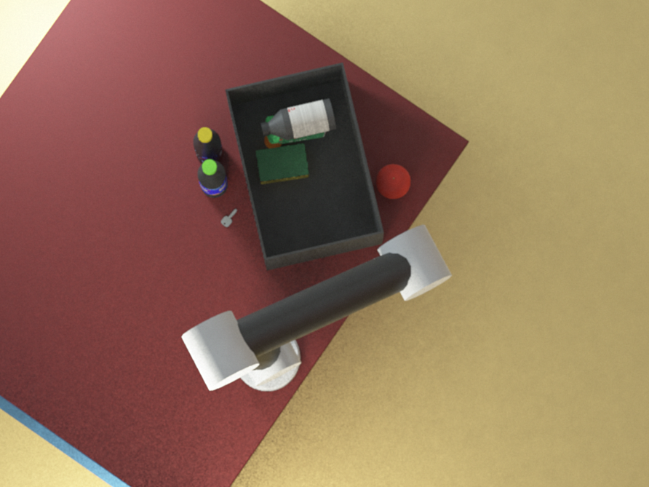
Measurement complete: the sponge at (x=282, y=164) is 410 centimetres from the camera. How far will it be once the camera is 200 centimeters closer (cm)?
210 centimeters

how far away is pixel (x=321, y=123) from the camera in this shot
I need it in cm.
402 centimeters

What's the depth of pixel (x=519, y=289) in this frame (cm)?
455 centimeters

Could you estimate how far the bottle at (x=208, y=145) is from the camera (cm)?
401 centimeters

